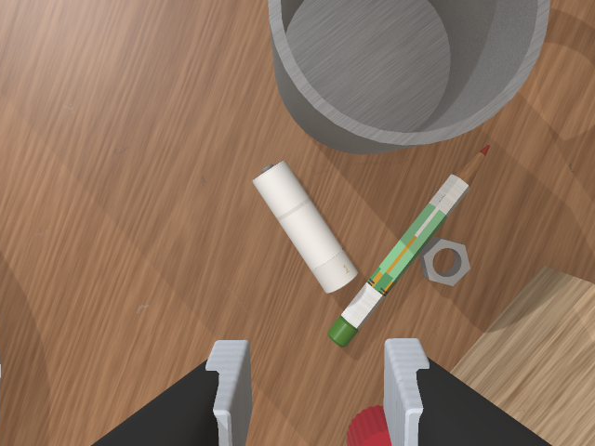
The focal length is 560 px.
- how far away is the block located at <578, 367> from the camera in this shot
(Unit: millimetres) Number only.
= 183
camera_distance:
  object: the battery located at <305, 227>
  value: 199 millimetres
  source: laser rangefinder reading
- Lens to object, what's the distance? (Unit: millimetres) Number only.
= 199
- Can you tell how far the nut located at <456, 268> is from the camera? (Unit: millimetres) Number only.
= 211
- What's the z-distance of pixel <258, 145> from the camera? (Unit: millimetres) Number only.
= 210
